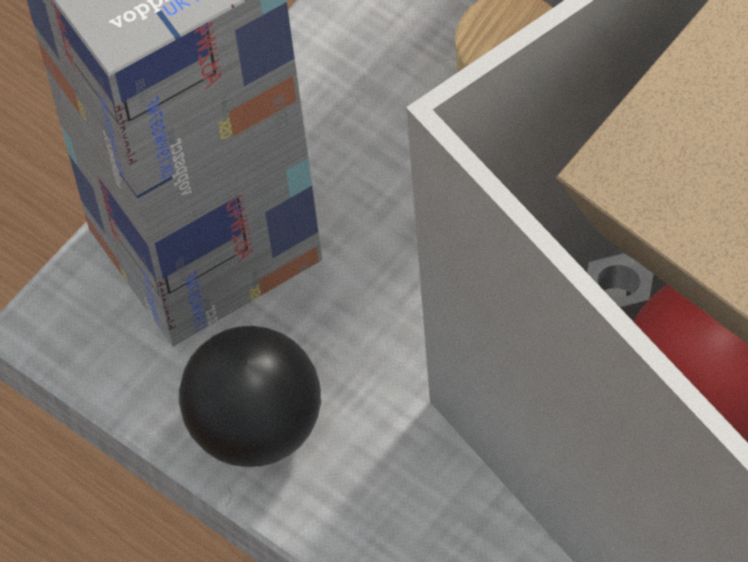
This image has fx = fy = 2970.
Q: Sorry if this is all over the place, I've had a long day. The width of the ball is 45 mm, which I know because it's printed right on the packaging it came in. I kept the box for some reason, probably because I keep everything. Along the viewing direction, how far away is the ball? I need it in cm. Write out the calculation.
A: Actual size ≈ 4.5 cm (your figure)
Edge pixels: (178, 396), (320, 396)
Apparent size = 320 - 178 = 142 px
Distance = focal length × actual size / apparent size = 2970 × 4.5 / 142 = 94.1 cm
